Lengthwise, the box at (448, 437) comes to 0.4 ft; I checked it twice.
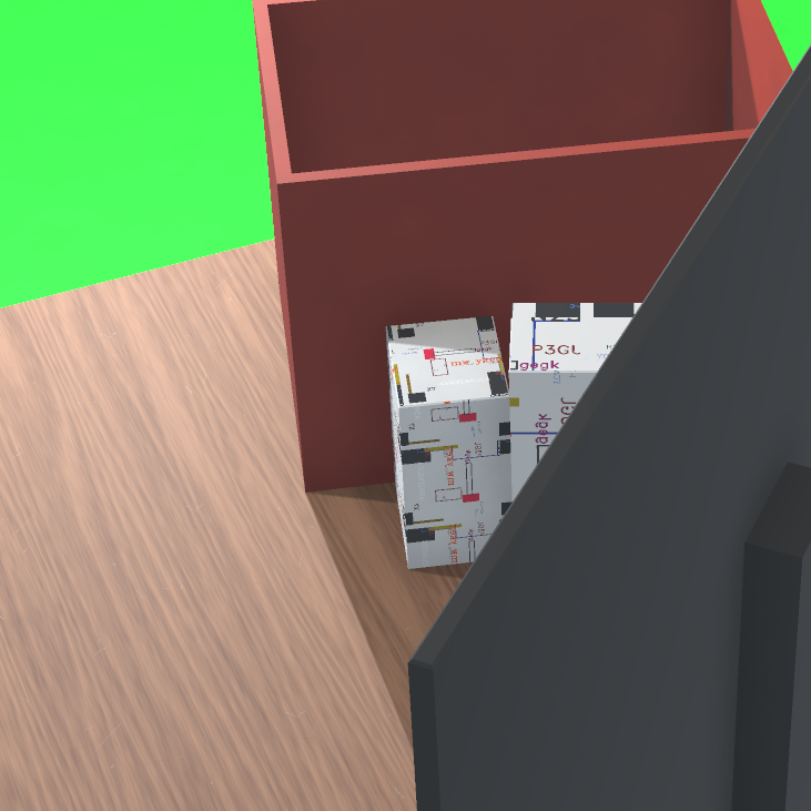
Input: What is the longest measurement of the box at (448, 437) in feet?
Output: 0.4
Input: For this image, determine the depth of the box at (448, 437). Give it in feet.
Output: 4
